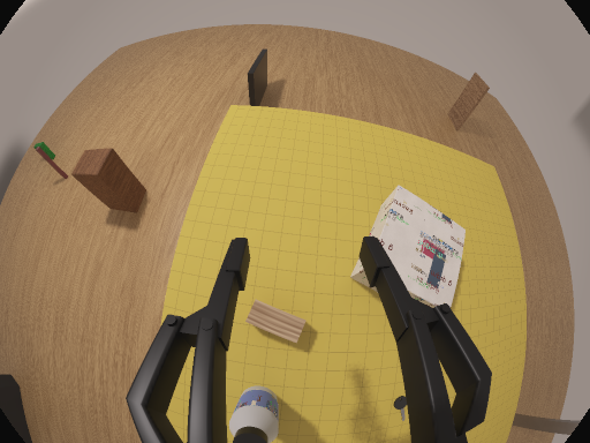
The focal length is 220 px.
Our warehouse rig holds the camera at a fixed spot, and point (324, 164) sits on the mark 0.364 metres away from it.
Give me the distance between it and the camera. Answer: 0.364 metres.
